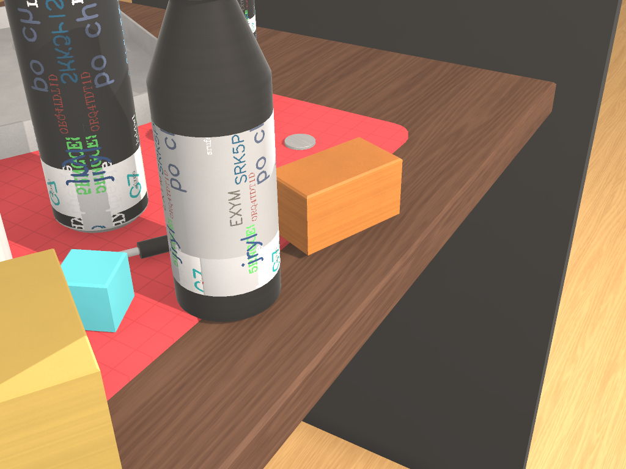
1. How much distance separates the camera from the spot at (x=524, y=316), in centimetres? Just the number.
90
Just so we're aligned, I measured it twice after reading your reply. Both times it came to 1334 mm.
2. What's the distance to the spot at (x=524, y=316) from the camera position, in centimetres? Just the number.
133.4
